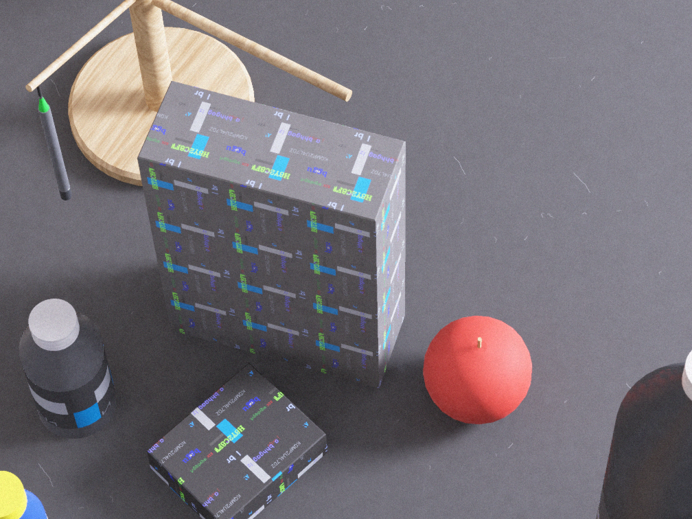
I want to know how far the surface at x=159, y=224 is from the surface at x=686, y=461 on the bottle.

About 38.5 cm, straight-line.

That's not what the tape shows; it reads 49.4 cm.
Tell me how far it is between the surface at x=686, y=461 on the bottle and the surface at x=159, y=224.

I get 49.4 cm.

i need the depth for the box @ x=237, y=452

That's 177.3 cm.

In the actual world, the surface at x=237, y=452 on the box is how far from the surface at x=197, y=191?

I get 24.7 cm.

